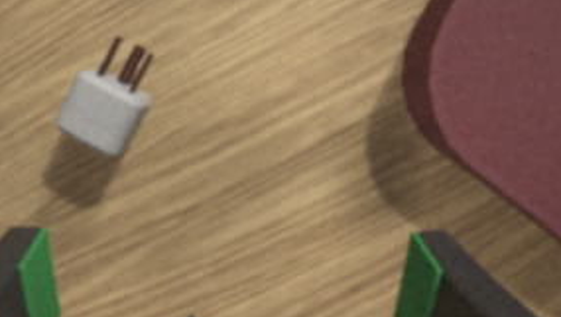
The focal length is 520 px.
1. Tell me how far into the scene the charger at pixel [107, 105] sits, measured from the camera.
16.2 centimeters
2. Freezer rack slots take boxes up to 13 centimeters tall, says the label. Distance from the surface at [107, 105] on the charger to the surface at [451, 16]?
12 centimeters
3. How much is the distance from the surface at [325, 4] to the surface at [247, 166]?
7 centimeters
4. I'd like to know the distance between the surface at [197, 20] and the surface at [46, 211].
9.9 centimeters
